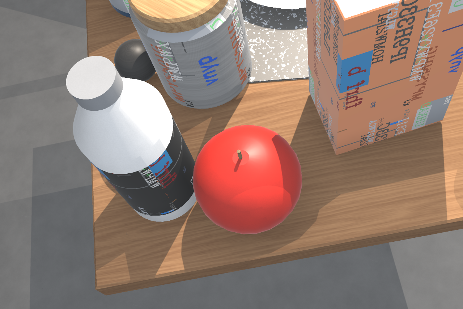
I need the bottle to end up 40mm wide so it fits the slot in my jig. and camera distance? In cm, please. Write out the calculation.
True size ≈ 6.2 cm
Opposite edges: (96, 168), (166, 106)
Size in pixels = sqrt((166 - 96)^2 + (168 - 106)^2) = 94 px
Focal length ≈ 540 px
Distance = focal length * true size / size in pixels = 540 * 6.2 / 94 = 35.6 cm
